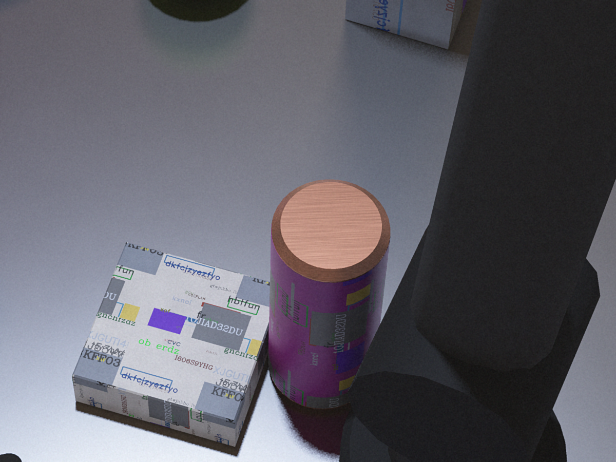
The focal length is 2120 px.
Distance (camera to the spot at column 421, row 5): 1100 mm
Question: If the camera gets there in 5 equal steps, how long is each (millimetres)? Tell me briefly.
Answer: It works out to 220 mm.

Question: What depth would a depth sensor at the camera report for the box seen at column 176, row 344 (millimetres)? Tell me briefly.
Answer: The camera is 998 mm from the box seen at column 176, row 344.

